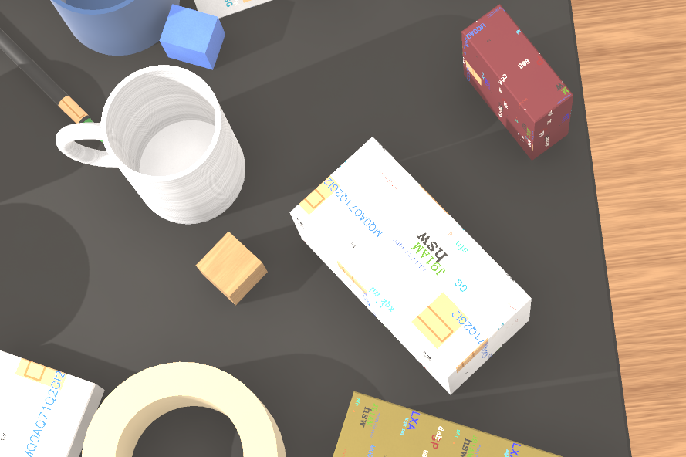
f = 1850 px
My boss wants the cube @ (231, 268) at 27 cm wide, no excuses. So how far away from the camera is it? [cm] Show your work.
Real span: about 3.6 cm
Opposite edges: (211, 248), (252, 287)
Apparent span = sqrt((252 - 211)^2 + (287 - 248)^2) = 57 px
Depth = focal length * real span / apparent span = 1850 * 3.6 / 57 = 116.8 cm
